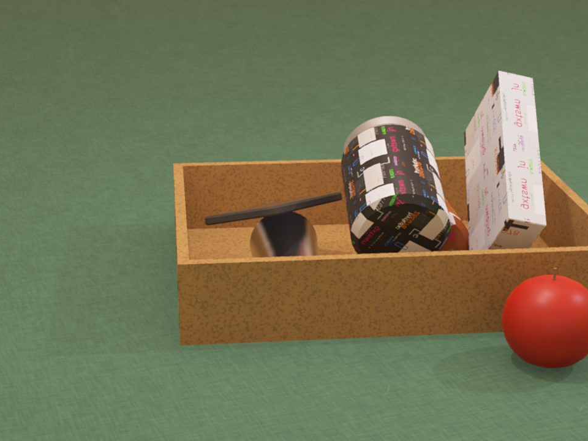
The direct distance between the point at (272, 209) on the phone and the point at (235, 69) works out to 108 centimeters.
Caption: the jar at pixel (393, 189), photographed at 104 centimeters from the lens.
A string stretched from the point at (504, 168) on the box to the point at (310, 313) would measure 22 centimeters.
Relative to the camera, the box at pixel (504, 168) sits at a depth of 108 centimeters.
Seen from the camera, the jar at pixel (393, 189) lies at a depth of 104 centimeters.
